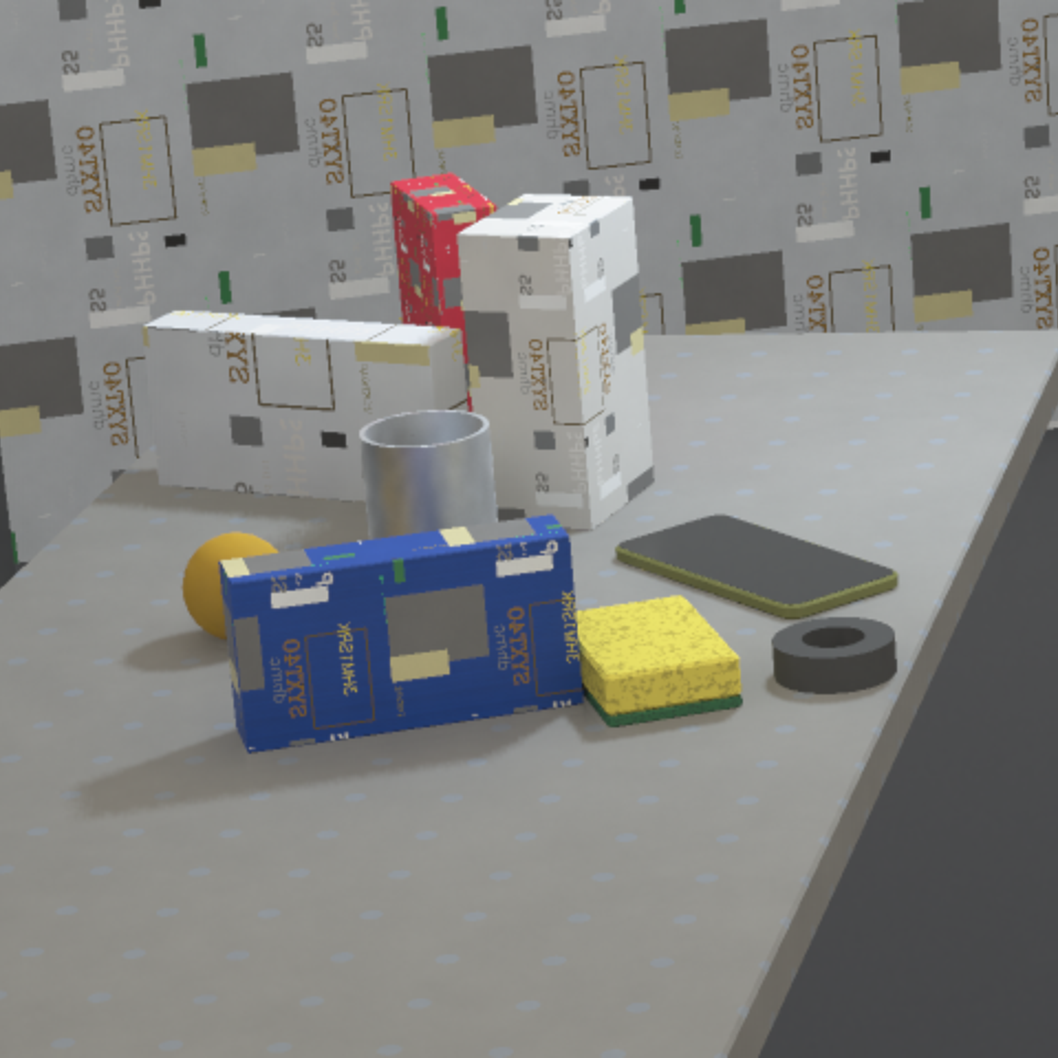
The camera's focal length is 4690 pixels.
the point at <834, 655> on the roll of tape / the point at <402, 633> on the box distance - 0.21 m
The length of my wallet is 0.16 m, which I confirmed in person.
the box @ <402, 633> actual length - 0.17 m
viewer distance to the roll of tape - 2.32 m
